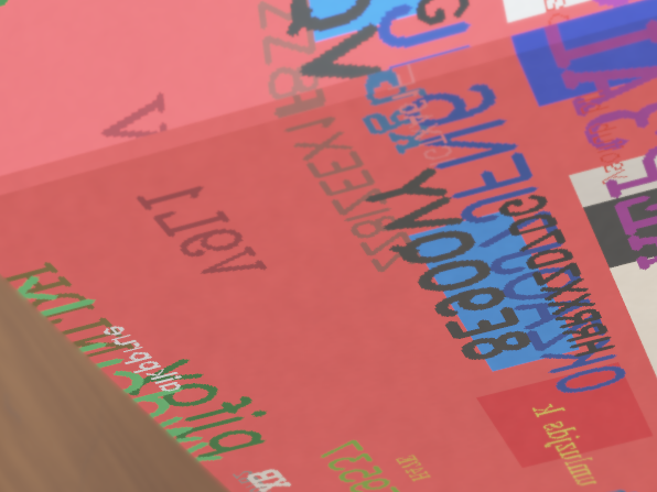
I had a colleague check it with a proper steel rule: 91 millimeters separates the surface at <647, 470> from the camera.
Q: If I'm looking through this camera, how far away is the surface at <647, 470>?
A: 91 millimeters
